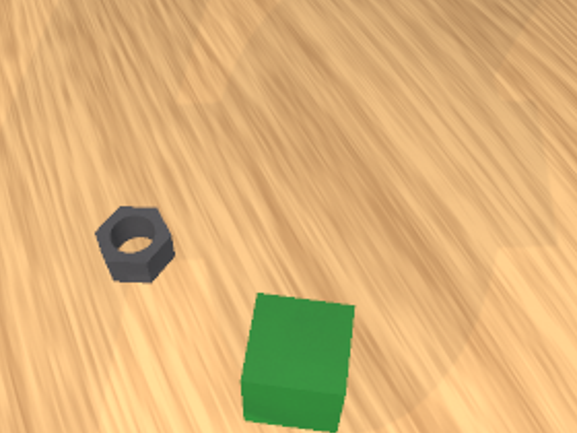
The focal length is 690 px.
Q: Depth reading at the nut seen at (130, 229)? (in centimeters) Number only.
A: 20
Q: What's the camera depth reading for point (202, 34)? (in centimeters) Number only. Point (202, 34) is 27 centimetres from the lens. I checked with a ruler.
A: 27
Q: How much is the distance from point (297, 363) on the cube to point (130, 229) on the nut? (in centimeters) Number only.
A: 7
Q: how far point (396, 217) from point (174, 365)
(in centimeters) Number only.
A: 8
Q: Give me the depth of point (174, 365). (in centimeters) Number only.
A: 18
